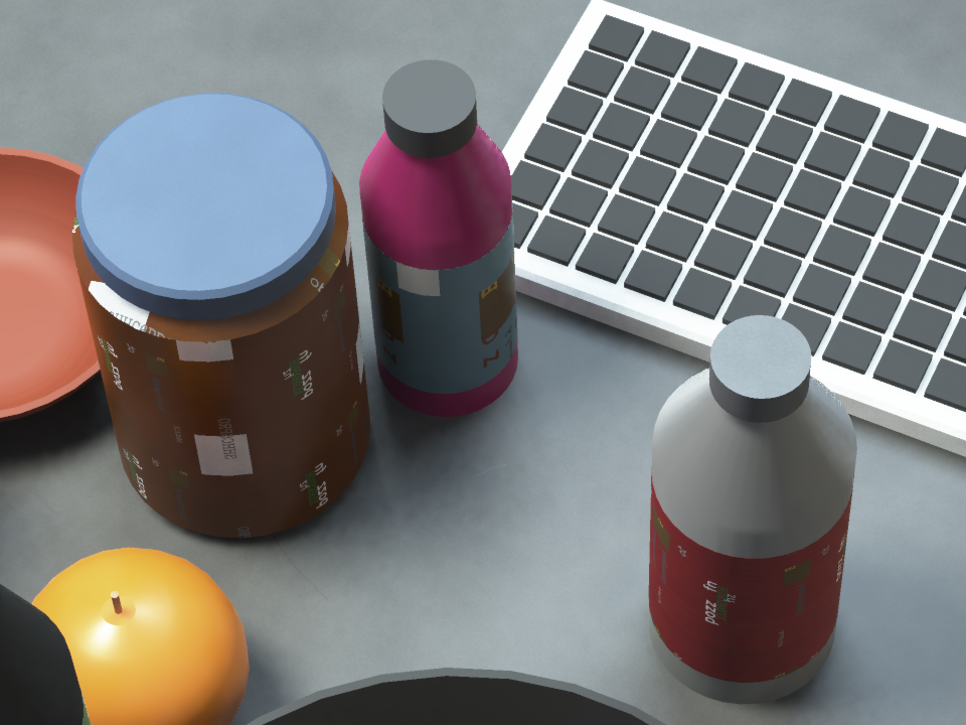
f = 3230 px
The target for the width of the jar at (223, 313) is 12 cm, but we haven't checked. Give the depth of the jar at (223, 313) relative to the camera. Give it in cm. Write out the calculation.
True size: about 8.7 cm
Endpoints: (90, 330), (356, 300)
Size in the image = sqrt((356 - 90)^2 + (330 - 300)^2) = 268 px
Depth = focal length * true size / size in the image = 3230 * 8.7 / 268 = 104.9 cm
